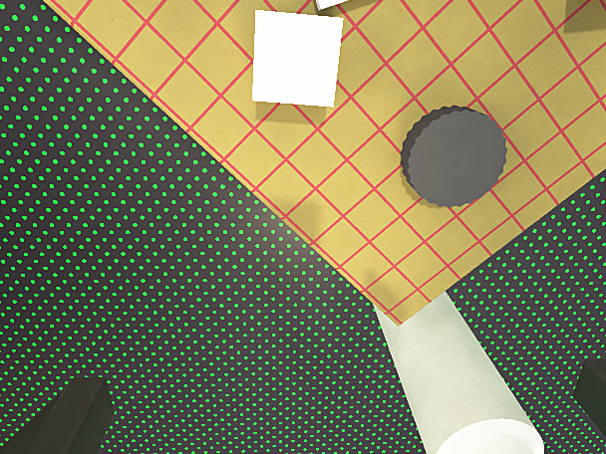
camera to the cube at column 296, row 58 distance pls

20 cm

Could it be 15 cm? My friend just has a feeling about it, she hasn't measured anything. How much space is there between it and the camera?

20 cm

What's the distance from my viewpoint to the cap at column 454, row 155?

25 cm

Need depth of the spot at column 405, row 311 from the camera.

31 cm

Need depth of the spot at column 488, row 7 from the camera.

23 cm

